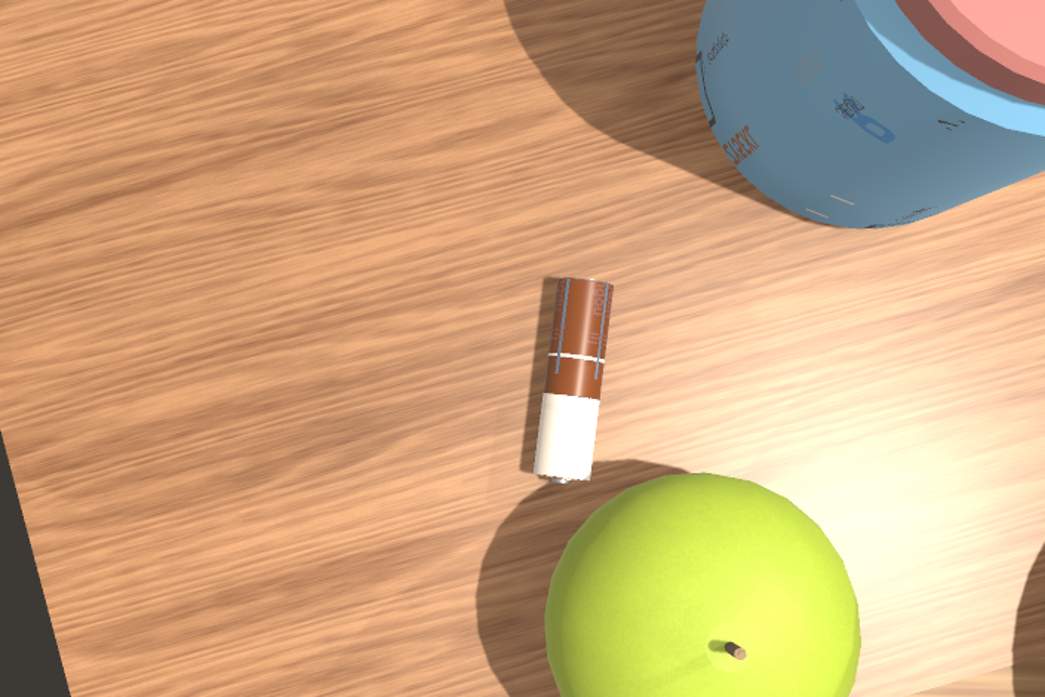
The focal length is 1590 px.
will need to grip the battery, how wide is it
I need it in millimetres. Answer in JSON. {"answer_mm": 14}
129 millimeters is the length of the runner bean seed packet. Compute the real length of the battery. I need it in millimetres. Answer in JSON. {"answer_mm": 51}
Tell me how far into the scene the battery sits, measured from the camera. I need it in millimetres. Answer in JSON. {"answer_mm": 395}
